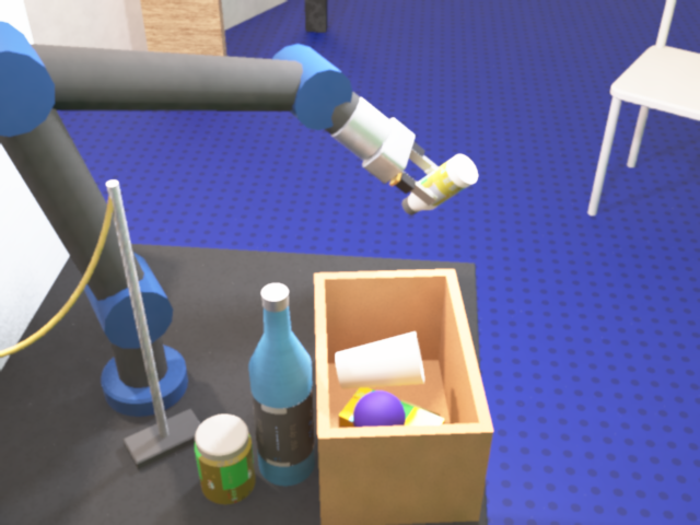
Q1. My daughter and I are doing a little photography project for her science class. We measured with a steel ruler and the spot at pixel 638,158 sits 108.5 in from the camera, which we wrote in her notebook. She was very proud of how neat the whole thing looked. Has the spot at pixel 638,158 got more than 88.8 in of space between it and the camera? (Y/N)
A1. Y

